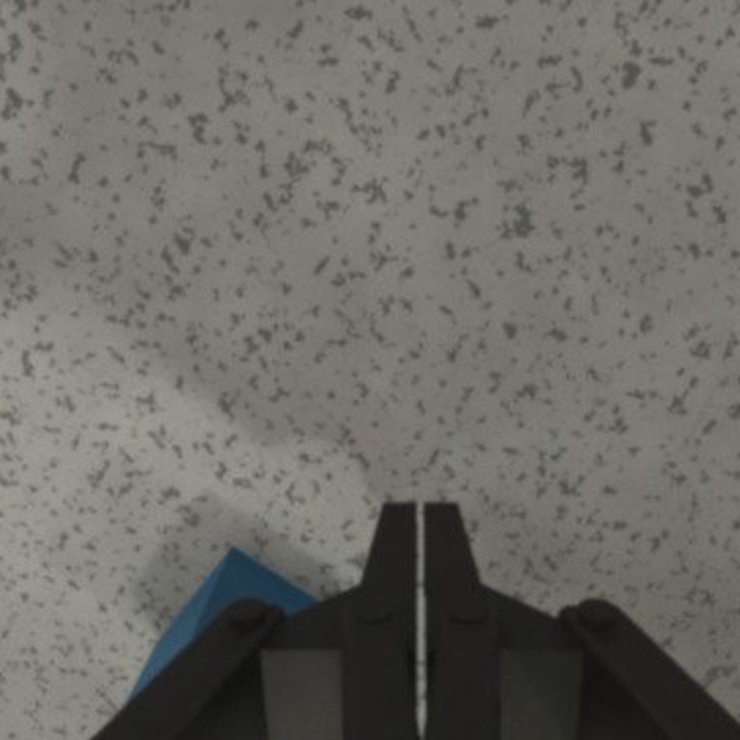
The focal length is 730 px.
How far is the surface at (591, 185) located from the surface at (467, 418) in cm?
4 cm

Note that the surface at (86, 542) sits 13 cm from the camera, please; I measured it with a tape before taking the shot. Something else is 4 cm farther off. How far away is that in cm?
17 cm

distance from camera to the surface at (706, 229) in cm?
11 cm

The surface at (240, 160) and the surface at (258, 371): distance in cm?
3 cm

